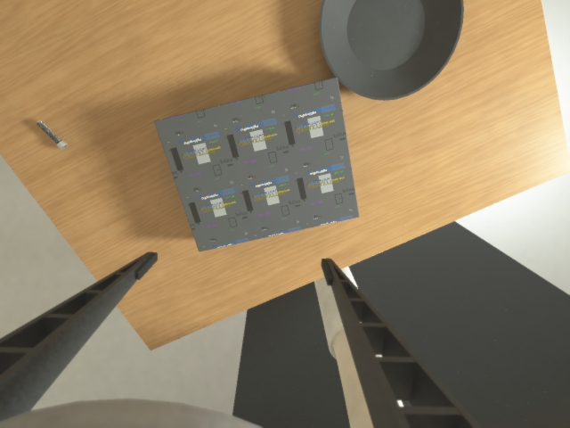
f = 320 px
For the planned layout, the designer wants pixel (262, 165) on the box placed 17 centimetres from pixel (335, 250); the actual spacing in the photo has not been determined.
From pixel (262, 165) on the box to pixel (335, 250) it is 19 centimetres.
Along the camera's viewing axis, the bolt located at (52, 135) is 44 centimetres out.
